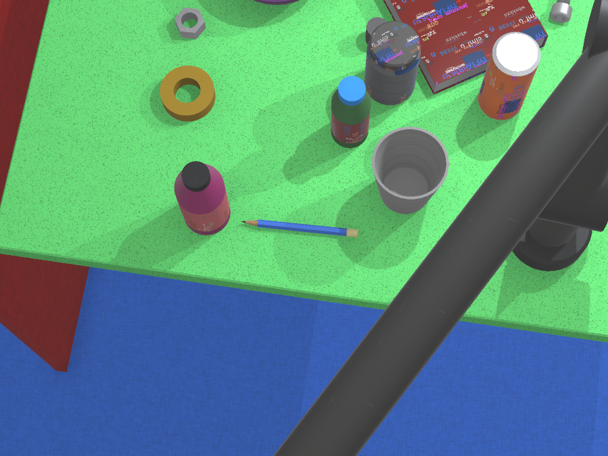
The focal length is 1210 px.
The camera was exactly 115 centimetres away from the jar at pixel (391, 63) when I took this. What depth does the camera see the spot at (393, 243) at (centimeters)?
120 centimetres
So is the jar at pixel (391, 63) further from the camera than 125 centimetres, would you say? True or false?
False
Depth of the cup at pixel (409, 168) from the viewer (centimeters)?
122 centimetres
